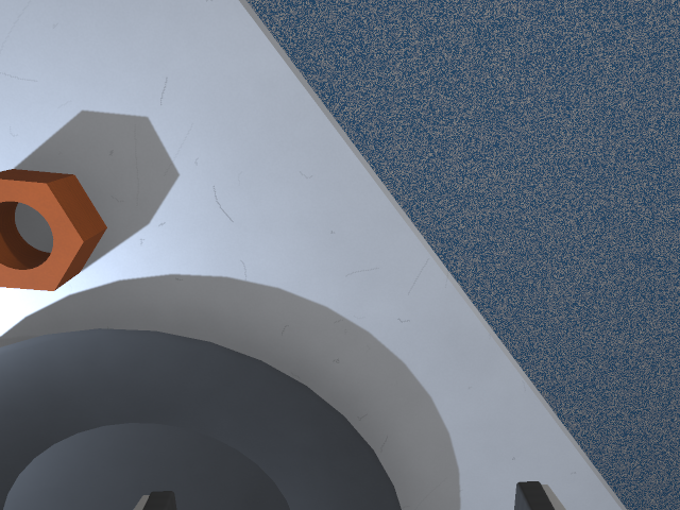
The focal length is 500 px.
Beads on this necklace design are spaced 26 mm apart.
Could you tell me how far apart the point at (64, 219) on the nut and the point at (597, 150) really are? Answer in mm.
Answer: 1100
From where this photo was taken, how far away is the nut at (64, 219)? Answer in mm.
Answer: 169
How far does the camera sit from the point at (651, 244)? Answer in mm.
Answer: 1112
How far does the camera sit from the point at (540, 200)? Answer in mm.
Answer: 1072
